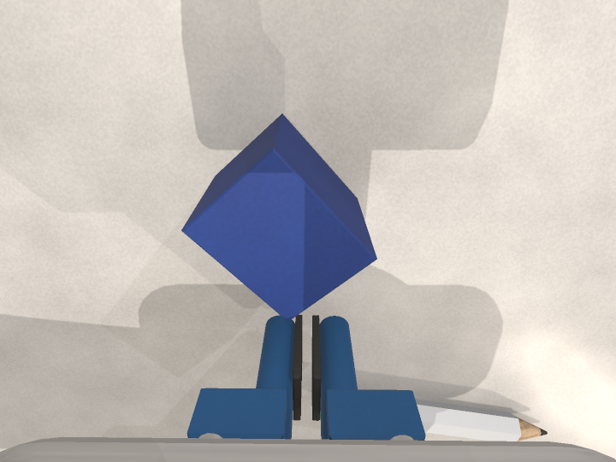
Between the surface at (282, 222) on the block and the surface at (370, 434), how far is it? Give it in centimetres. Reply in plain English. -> 5 centimeters or so.
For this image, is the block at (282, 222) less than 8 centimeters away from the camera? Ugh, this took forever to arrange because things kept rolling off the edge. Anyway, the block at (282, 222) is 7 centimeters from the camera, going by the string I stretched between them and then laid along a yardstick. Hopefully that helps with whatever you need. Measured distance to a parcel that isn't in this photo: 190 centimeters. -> Yes
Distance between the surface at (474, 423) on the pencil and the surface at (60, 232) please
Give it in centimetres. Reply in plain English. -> I get 15 centimeters.
